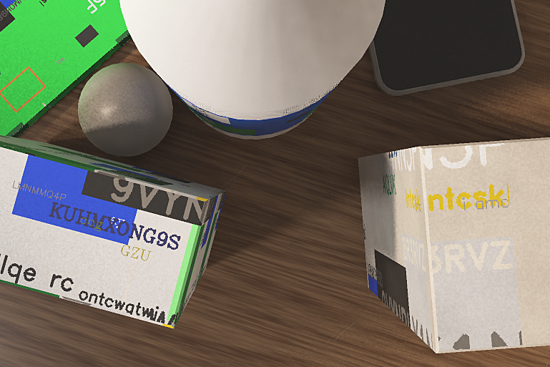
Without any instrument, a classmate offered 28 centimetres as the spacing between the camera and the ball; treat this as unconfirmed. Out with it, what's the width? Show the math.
Depth ~ 41.3 cm
Endpoints: (78, 109), (172, 109)
Span in pixels = 172 - 78 = 94 px
Focal length ~ 930 px
Physical span = depth * span in pixels / focal length = 41.3 * 94 / 930 = 4.2 cm
